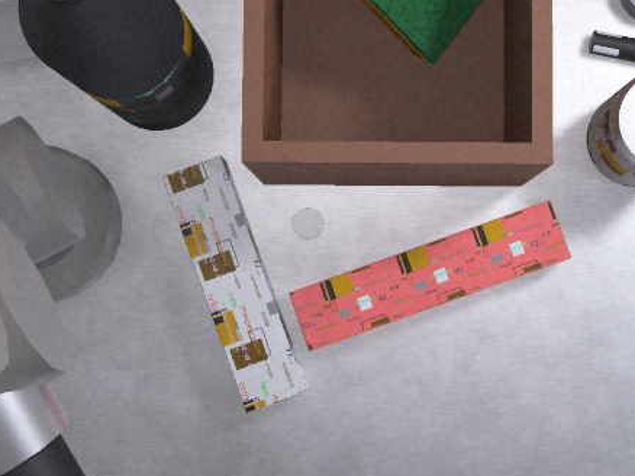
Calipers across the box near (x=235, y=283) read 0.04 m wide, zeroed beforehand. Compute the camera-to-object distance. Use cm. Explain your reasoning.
Real span = 4.0 cm, as given
Opposite edges: (205, 294), (266, 272)
Span in pixels = sqrt((266 - 205)^2 + (294 - 272)^2) = 65 px
Focal length ≈ 1240 px
Depth = focal length * real span / span in pixels = 1240 * 4.0 / 65 = 76.3 cm
